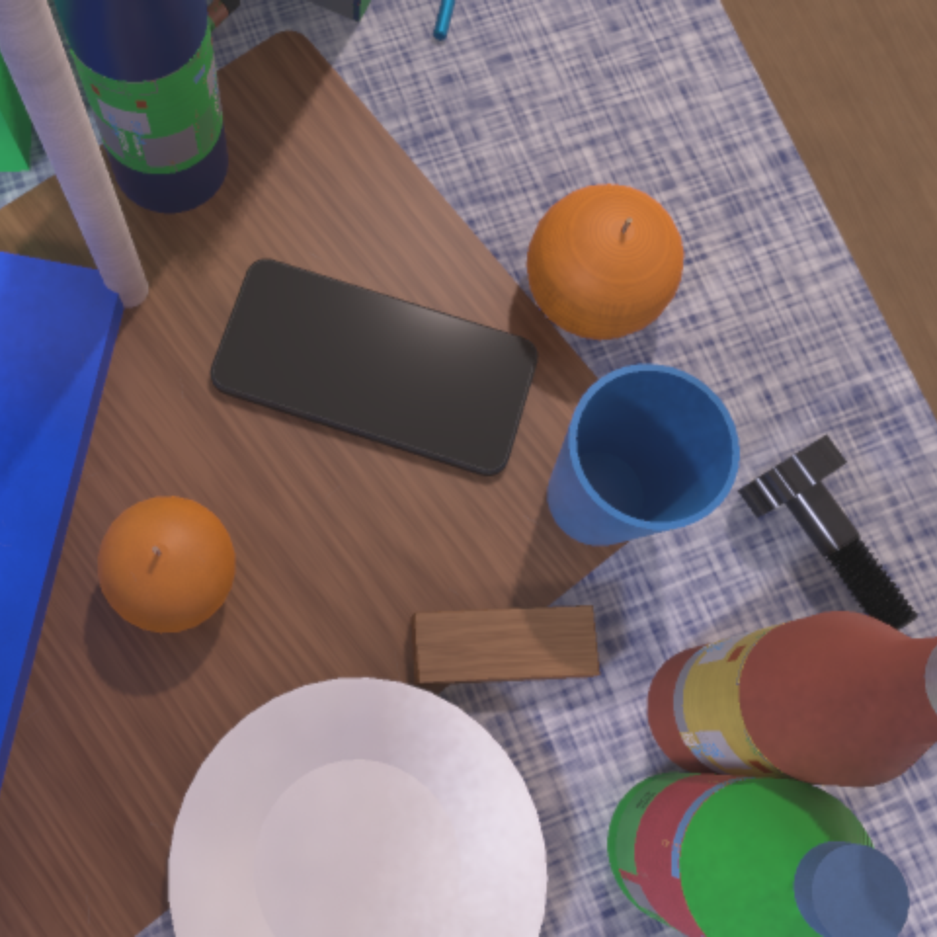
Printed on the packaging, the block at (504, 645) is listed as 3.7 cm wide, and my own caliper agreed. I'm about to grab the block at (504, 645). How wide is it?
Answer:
3.7 cm
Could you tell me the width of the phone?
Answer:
8.5 cm
